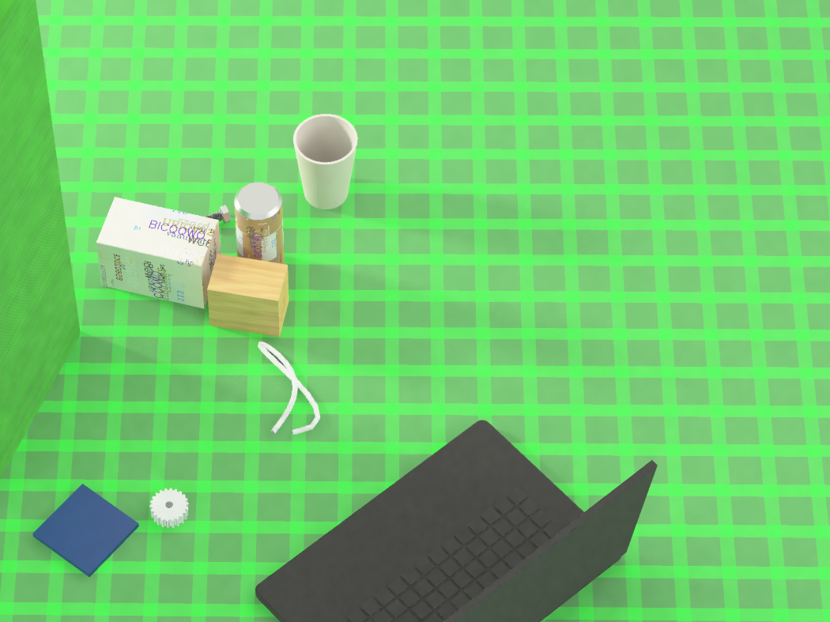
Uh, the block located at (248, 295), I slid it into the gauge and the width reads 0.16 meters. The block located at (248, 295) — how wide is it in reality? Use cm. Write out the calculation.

Physical size = 16.0 cm (given)
No estimate is needed, so the answer is 16.0 cm.
